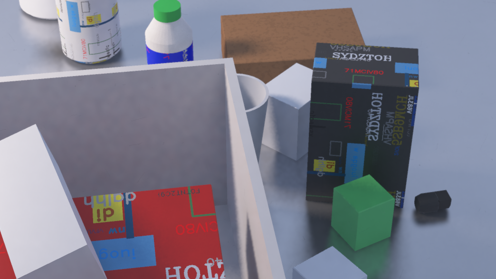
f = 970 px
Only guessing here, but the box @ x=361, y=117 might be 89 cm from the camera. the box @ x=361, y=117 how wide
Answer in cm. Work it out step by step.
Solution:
Depth: about 90.7 cm
Edge pixels: (309, 122), (413, 128)
Size in the image = sqrt((413 - 309)^2 + (128 - 122)^2) = 104 px
Actual size = depth * size in the image / focal length = 90.7 * 104 / 970 = 9.7 cm
